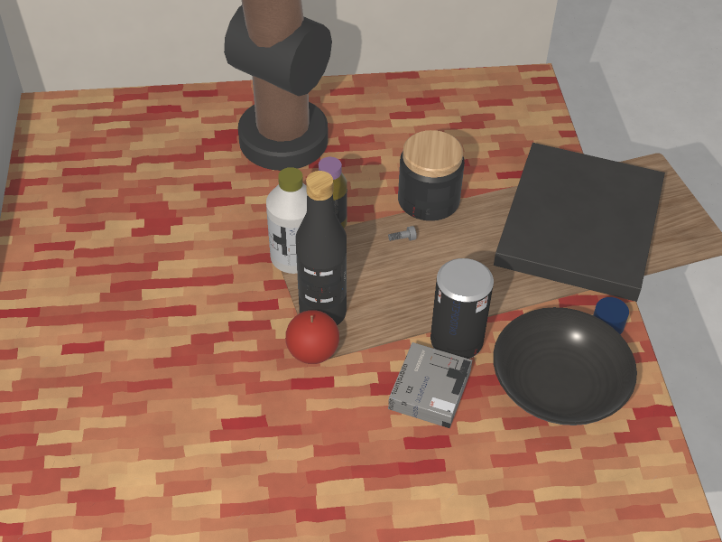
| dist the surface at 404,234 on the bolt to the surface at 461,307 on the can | 23cm. |
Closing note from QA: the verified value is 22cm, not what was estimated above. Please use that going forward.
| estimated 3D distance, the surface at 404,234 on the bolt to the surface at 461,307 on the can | 22cm. |
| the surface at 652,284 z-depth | 216cm. |
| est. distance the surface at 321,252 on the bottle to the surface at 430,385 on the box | 20cm. |
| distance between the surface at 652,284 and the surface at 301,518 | 127cm. |
